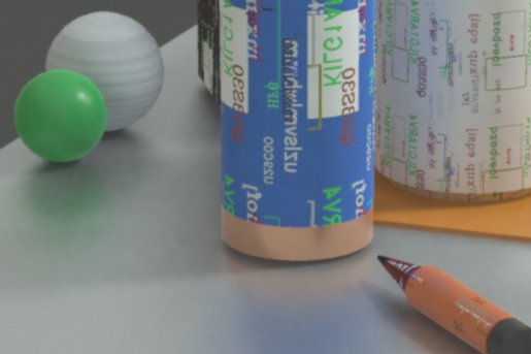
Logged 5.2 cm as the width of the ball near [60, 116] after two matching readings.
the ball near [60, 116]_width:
5.2 cm.
